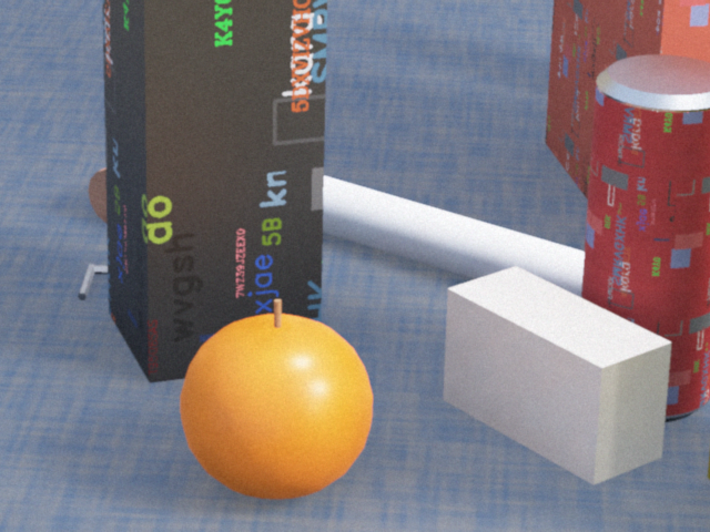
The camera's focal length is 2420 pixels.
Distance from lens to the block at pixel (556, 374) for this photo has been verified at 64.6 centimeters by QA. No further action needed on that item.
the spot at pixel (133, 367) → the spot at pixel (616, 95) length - 16.4 centimeters
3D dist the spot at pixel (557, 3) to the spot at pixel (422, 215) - 12.2 centimeters
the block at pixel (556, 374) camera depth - 64.6 centimeters
